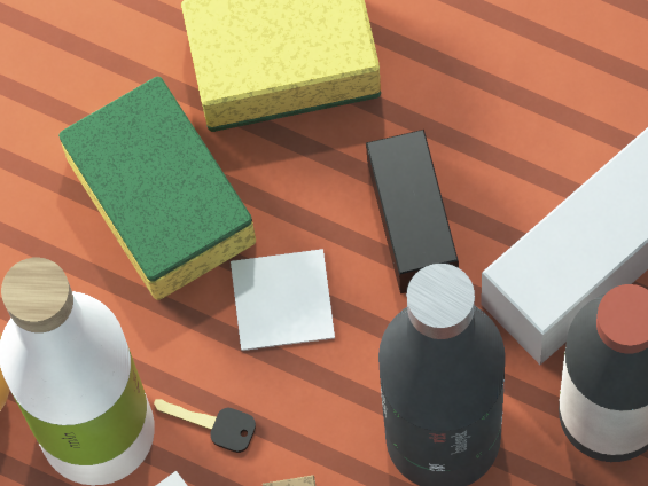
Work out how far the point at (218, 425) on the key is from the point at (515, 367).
0.16 metres
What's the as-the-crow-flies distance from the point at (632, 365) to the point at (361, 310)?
0.2 metres
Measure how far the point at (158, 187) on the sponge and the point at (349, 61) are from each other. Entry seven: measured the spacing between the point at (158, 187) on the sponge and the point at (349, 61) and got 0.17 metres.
0.17 metres
